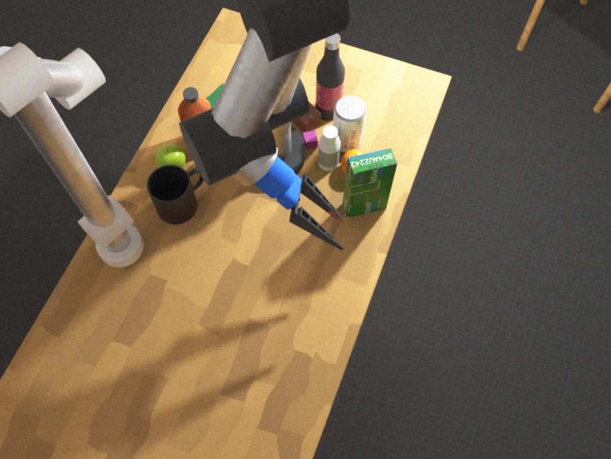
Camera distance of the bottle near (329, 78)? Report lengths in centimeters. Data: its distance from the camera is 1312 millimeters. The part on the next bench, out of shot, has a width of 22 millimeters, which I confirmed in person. 131.2 centimetres
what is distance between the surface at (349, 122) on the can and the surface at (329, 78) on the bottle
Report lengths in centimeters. 10.1 centimetres
